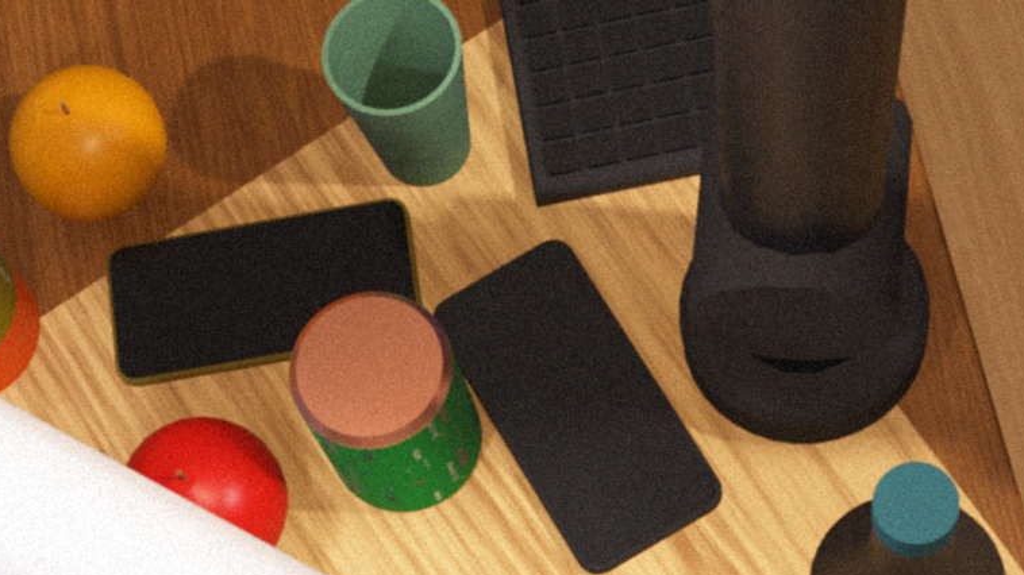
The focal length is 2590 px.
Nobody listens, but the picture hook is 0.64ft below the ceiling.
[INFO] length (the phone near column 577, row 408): 0.5ft
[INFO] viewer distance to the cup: 4.2ft
